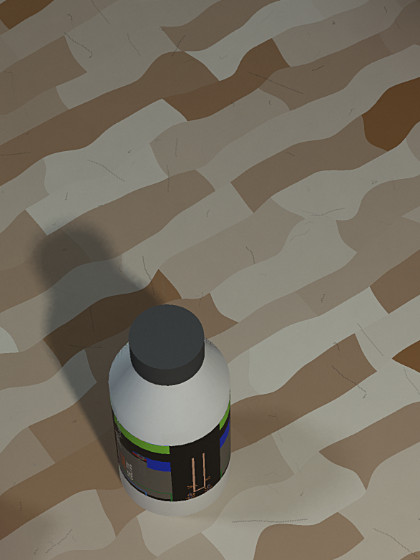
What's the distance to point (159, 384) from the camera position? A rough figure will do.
29 inches

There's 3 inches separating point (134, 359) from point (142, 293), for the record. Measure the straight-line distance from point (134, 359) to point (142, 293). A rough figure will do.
3 inches

